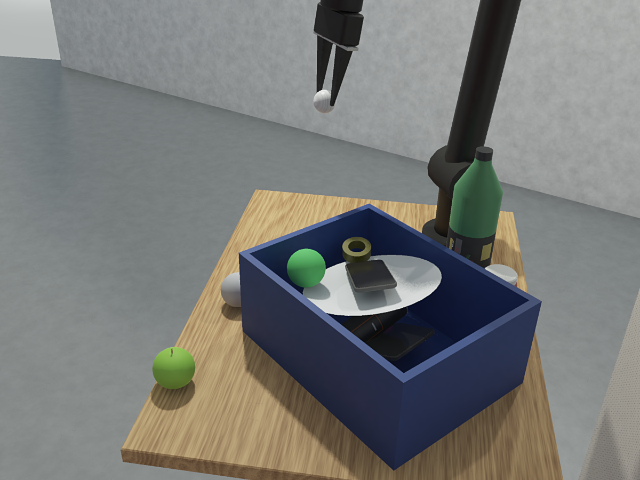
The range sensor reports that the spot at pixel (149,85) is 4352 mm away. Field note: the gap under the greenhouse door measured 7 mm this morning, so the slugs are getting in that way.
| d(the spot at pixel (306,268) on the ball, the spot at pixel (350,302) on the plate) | 79 mm |
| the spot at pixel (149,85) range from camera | 4352 mm |
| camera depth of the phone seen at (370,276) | 974 mm |
